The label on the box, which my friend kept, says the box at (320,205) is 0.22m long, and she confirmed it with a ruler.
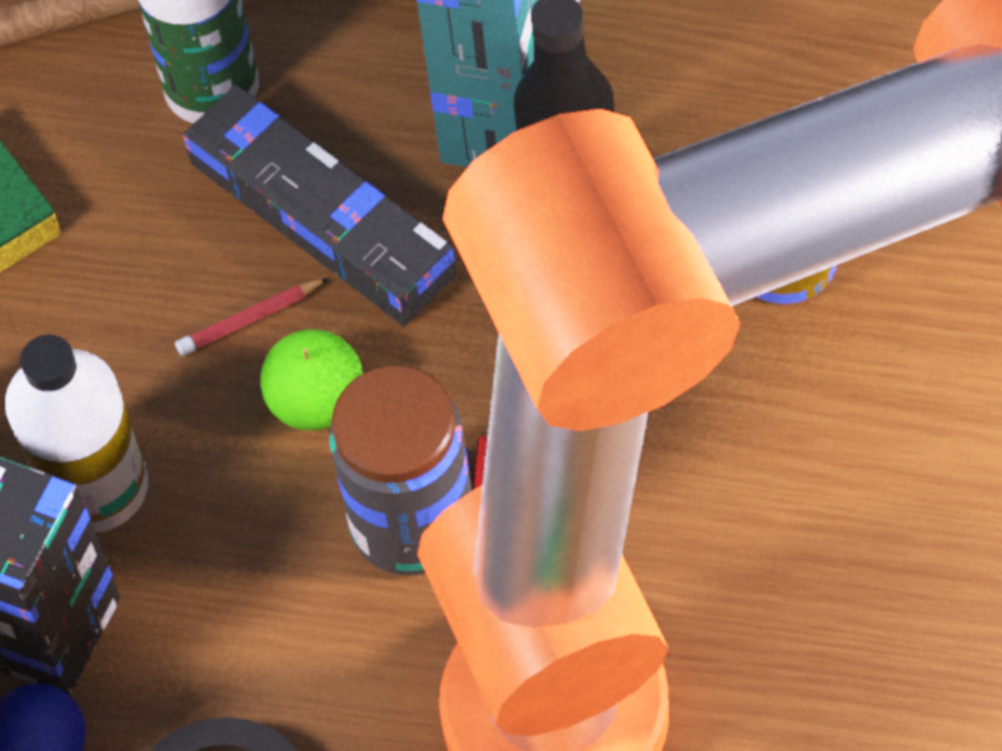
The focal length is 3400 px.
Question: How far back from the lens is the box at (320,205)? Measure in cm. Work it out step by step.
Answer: True span = 22.0 cm (from the question)
Edges: (203, 114), (436, 293)
Span in pixels = √((436 - 203)² + (293 - 114)²) = 294 px
Distance from the camera = focal length · true span / span in pixels = 3400 · 22.0 / 294 = 254.4 cm
